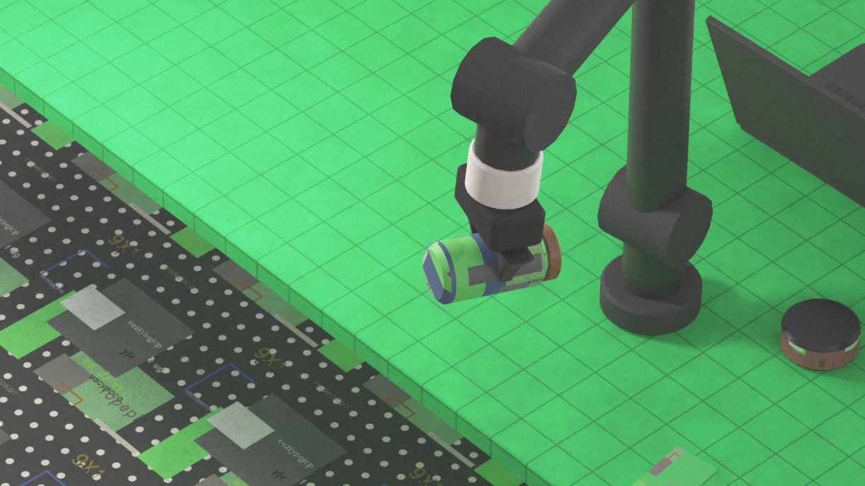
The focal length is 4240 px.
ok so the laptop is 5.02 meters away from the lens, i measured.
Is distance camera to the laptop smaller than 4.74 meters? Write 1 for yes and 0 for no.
0
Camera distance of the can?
4.92 meters
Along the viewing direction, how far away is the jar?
4.6 meters
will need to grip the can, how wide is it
0.09 meters
